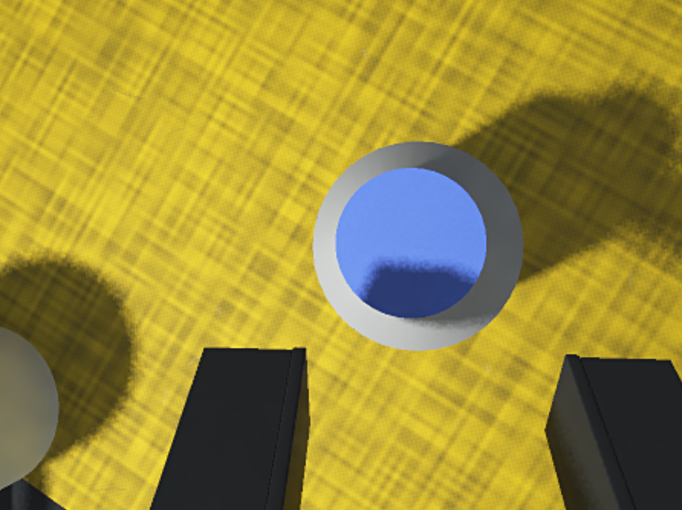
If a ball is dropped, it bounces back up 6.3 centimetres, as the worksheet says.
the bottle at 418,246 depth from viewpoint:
12.2 centimetres
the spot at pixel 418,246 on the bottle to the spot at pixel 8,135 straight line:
20.5 centimetres
